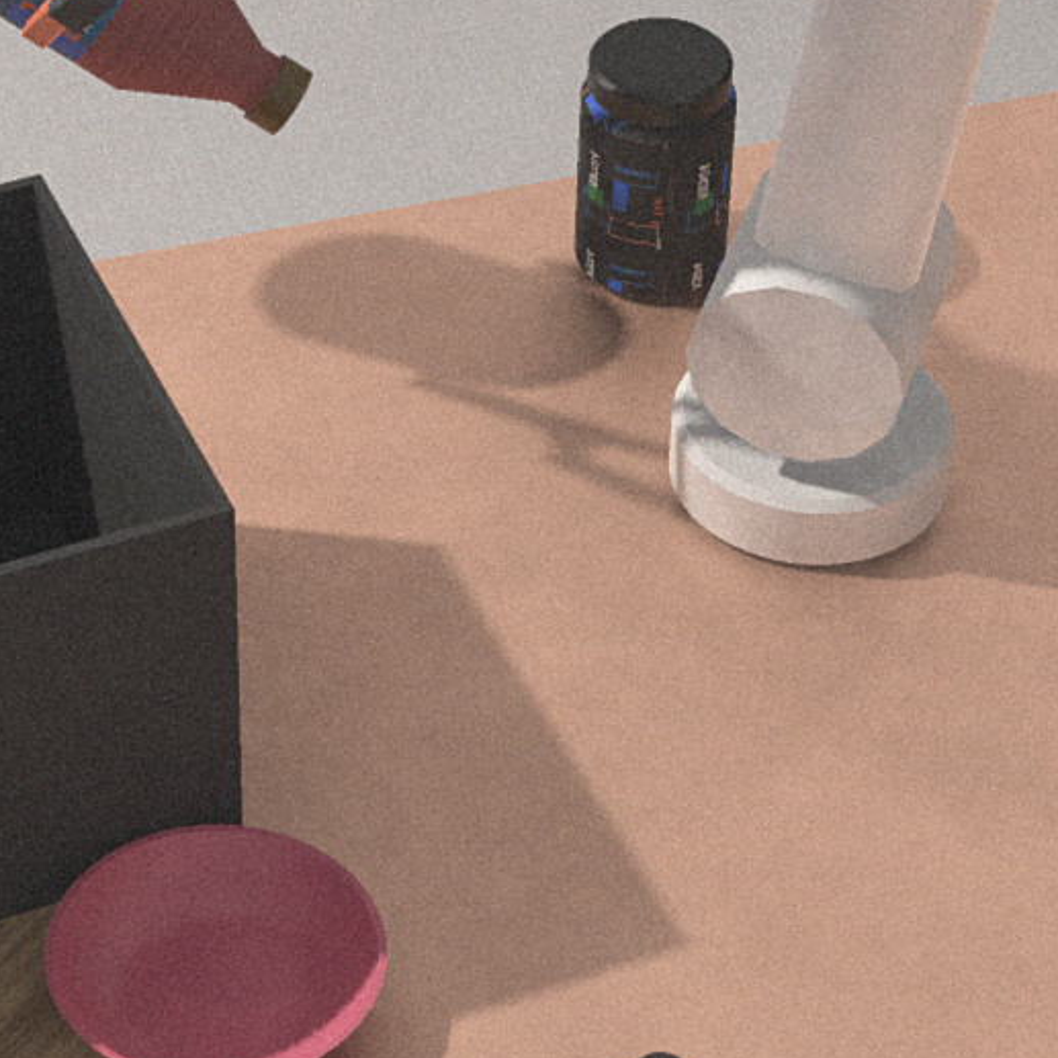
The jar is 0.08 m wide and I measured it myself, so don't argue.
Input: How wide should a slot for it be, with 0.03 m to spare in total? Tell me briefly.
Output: It works out to 0.11 m.
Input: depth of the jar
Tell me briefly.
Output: The depth is 2.27 m.
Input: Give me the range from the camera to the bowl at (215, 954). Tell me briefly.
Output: 1.99 m.
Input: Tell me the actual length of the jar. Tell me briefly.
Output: 0.15 m.
